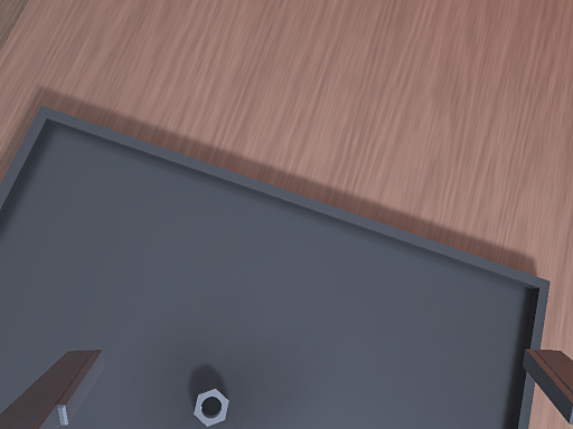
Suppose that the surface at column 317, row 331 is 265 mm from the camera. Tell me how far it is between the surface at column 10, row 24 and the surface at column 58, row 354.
about 1178 mm
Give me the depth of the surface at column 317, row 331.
265 mm
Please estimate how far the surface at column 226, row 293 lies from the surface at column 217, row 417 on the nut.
about 64 mm
